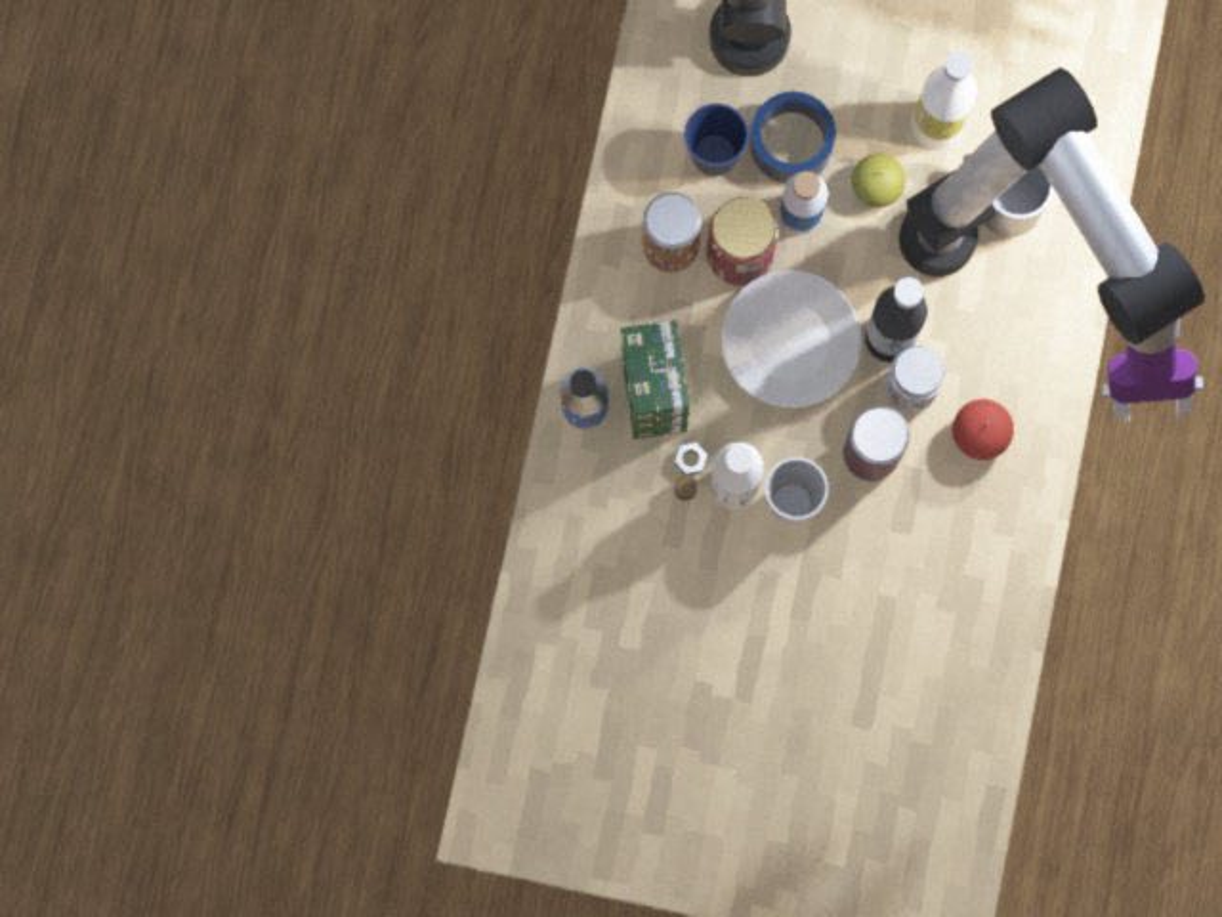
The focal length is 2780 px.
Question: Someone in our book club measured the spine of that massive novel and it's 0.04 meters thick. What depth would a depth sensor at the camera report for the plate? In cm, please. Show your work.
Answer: True size ≈ 15.9 cm
Edge pixels: (722, 339), (860, 339)
Apparent size = 860 − 722 = 138 px
Depth = focal length × true size ÷ apparent size = 2780 × 15.9 ÷ 138 = 320.3 cm
